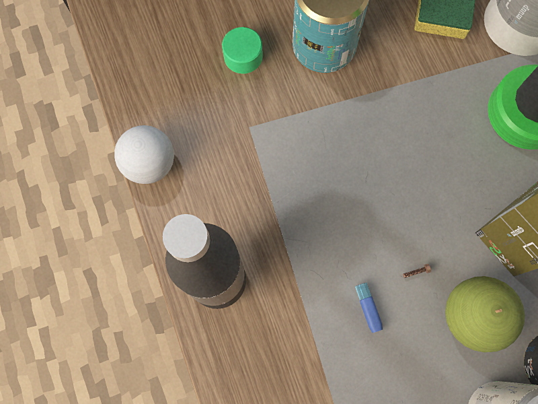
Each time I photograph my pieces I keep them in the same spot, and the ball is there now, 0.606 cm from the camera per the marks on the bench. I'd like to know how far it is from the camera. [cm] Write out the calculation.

0.606 cm can't be right, so I'll go by the picture.
Actual size ≈ 6.0 cm
Opposite edges: (114, 154), (173, 154)
Size in the image = 173 - 114 = 59 px
Focal length ≈ 590 px
Depth = focal length · actual size / size in the image = 590 · 6.0 / 59 = 60.0 cm
